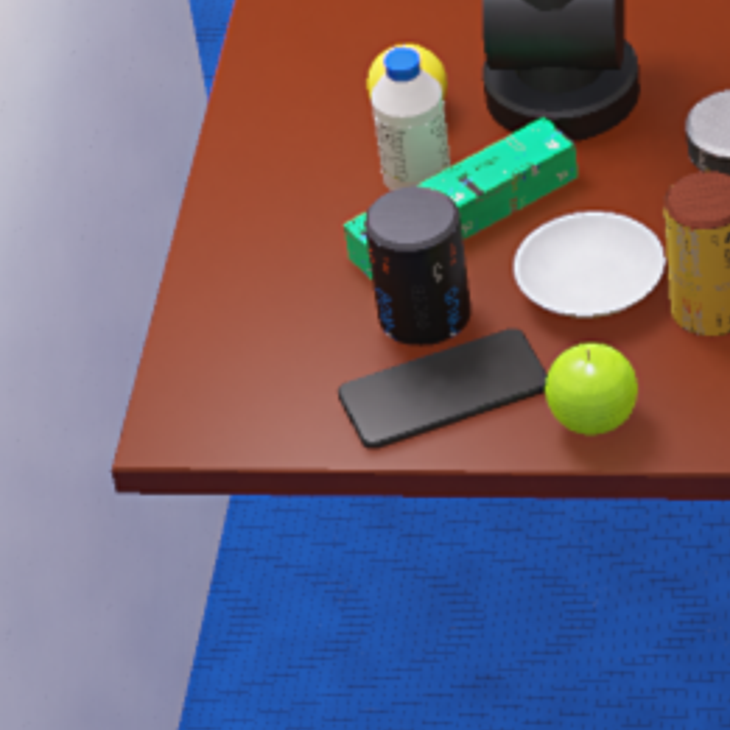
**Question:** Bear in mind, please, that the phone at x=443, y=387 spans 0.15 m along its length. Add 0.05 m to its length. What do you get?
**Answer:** 0.2 m

